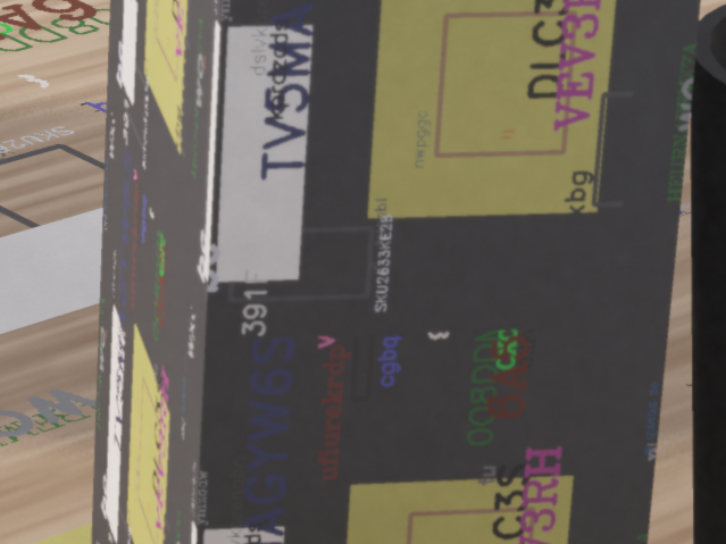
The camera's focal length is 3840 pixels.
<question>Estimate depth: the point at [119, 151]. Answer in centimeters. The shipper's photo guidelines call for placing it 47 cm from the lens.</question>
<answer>60.5 cm</answer>
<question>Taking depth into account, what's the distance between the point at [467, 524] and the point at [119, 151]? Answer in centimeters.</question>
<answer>9.2 cm</answer>
